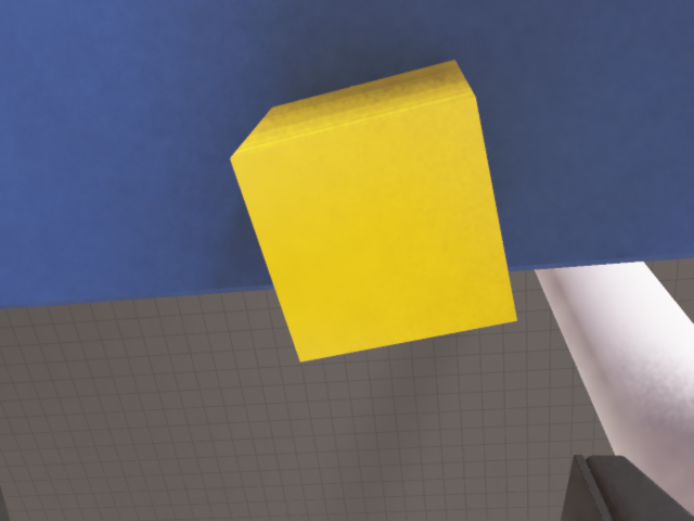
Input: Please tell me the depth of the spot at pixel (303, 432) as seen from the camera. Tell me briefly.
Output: 132.6 cm from the camera.
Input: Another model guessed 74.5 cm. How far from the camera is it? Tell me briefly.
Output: Roughly 132.6 cm.
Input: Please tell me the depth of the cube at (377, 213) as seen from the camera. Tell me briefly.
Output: It's roughly 8.5 cm from the lens.
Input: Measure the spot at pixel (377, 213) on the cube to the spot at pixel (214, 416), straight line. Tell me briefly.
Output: approx 130.8 cm
